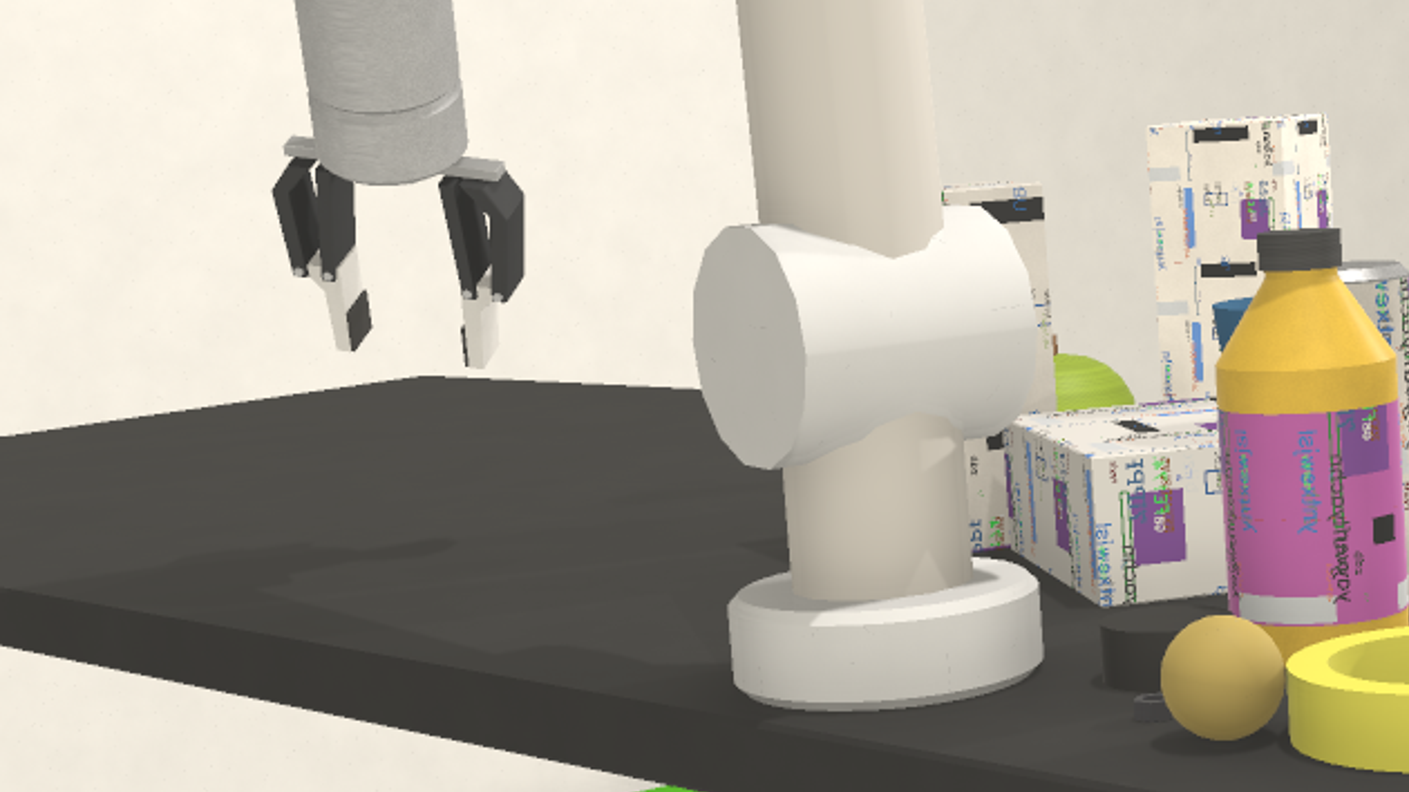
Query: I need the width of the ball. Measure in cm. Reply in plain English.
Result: The span of the ball from edge to edge is 3.9 cm.
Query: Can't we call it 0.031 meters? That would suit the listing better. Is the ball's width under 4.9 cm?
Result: Yep
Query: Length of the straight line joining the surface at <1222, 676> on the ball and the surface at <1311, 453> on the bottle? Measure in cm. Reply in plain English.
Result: As the crow flies, the surface at <1222, 676> on the ball to the surface at <1311, 453> on the bottle is 13.2 cm.
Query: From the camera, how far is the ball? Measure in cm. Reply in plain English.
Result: The ball is at a depth of 86.2 cm.
